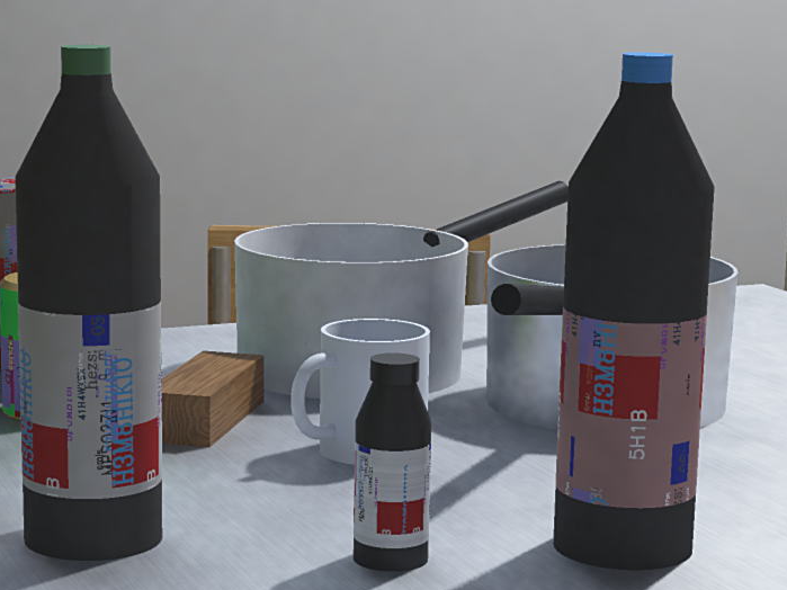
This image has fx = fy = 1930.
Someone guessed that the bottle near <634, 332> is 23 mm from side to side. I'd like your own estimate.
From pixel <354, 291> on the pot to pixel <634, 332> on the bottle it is 439 mm.
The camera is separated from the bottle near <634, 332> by 1150 mm.
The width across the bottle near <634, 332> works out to 86 mm.
